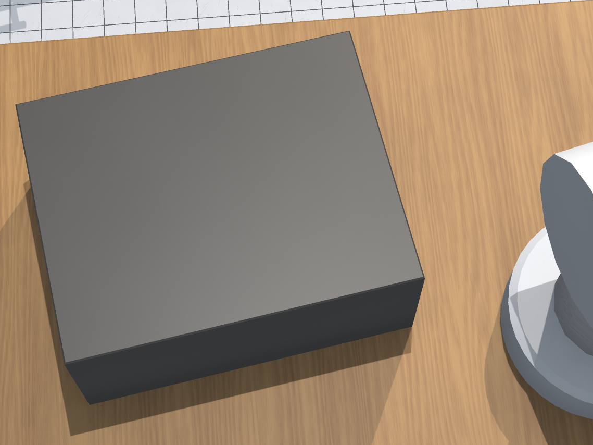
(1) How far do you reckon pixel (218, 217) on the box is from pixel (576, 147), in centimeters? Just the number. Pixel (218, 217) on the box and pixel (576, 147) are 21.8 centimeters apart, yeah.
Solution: 21.8
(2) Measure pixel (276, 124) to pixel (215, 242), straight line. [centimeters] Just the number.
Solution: 8.3
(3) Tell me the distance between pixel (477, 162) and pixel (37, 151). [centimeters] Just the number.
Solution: 29.6
